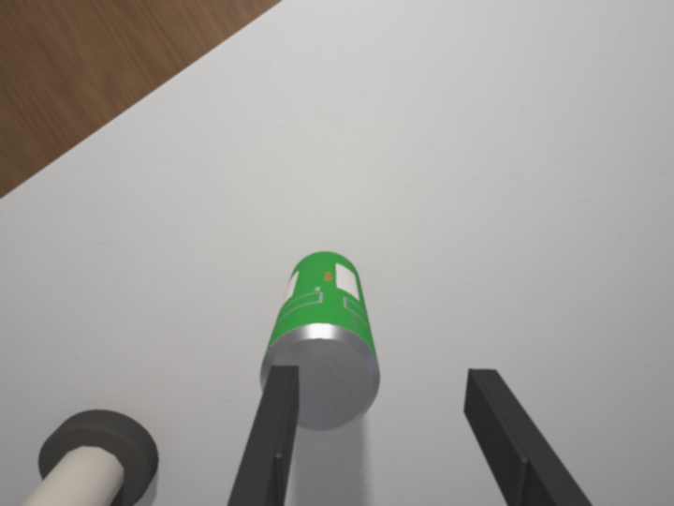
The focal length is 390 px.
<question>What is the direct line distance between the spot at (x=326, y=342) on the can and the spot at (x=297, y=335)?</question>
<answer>Approximately 12 mm.</answer>
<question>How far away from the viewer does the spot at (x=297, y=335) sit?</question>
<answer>Approximately 161 mm.</answer>
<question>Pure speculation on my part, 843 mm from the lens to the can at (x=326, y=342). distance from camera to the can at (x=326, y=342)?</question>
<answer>Approximately 160 mm.</answer>
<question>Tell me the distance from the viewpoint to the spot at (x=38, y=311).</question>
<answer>Approximately 298 mm.</answer>
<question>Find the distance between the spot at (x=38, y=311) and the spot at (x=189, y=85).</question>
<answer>Approximately 209 mm.</answer>
